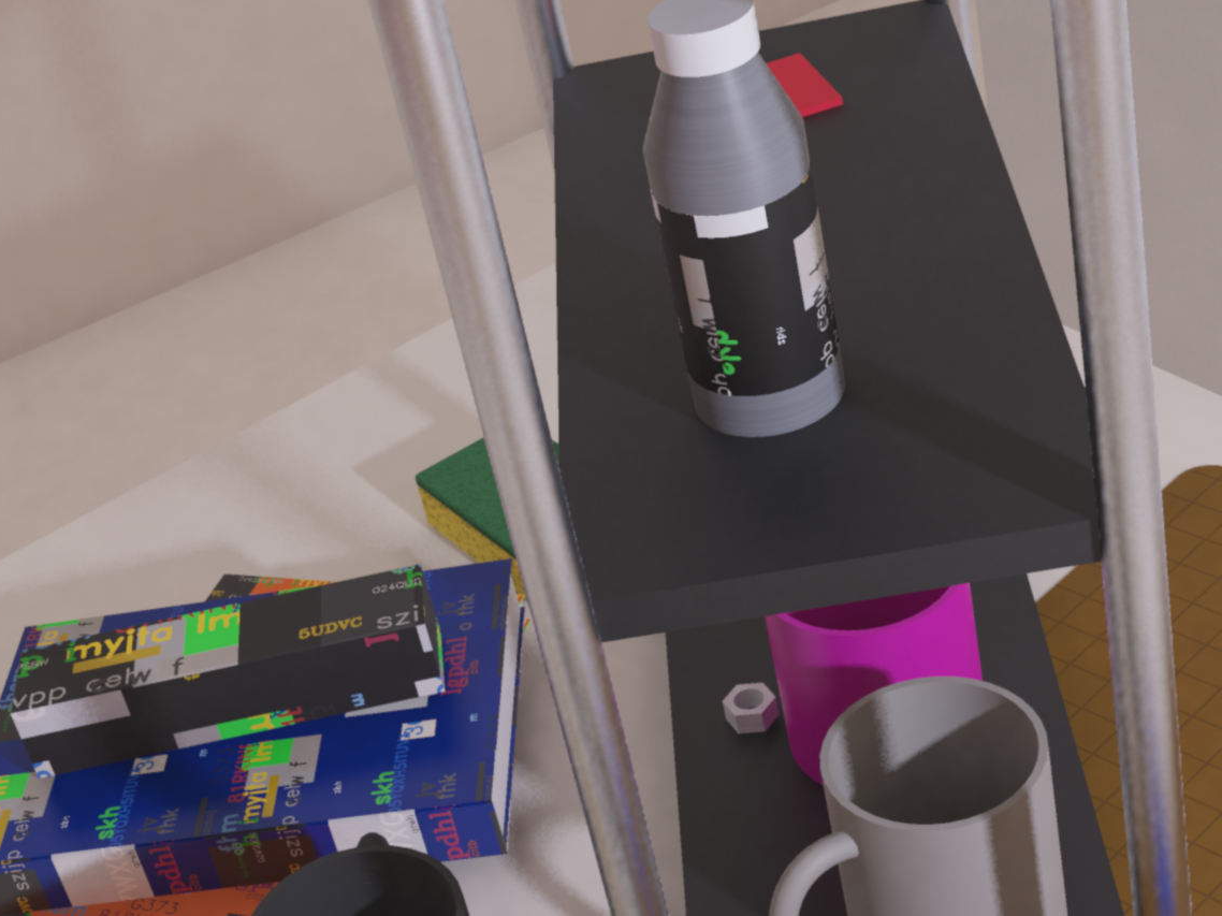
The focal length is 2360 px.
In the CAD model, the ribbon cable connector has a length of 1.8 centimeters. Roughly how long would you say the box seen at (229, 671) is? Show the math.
Depth ≈ 99.0 cm
Edges: (13, 717), (438, 626)
Size in pixels = √((438 - 13)² + (717 - 626)²) = 435 px
Actual size = depth · size in pixels / focal length = 99.0 · 435 / 2360 = 18.2 cm
